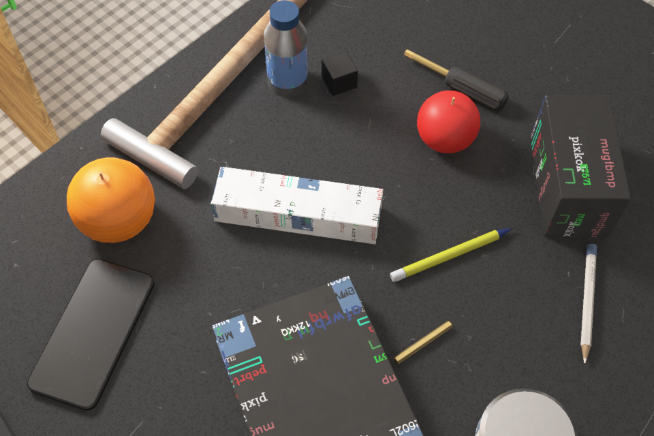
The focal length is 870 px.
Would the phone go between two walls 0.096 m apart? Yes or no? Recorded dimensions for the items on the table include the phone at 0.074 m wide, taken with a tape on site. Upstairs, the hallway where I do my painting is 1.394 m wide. Yes.
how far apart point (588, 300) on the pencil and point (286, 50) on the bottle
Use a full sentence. The straight-line distance between point (588, 300) on the pencil and point (286, 50) on the bottle is 0.417 m.
